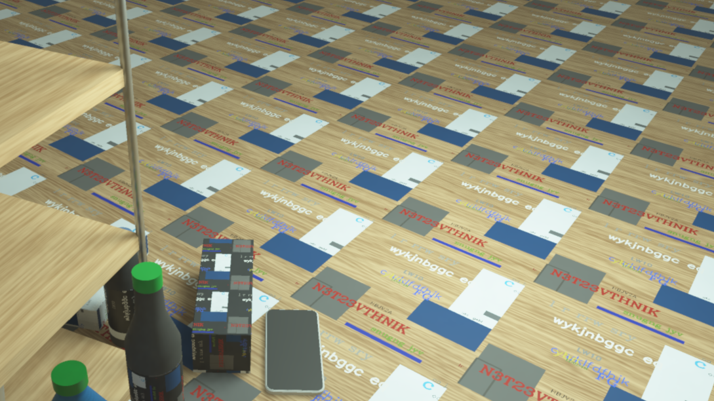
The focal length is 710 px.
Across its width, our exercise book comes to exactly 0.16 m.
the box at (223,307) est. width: 0.072 m
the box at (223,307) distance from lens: 0.908 m
